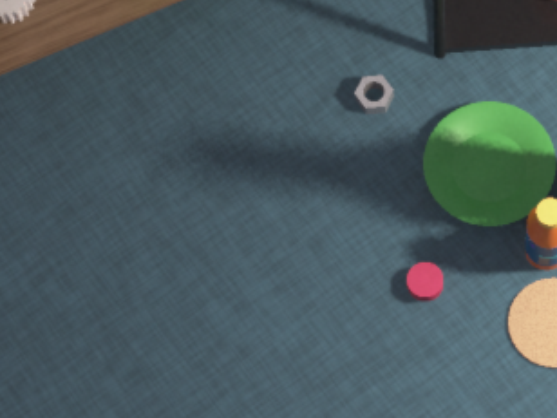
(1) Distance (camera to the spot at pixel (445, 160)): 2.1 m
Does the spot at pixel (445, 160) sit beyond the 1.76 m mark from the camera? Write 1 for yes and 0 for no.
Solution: 1
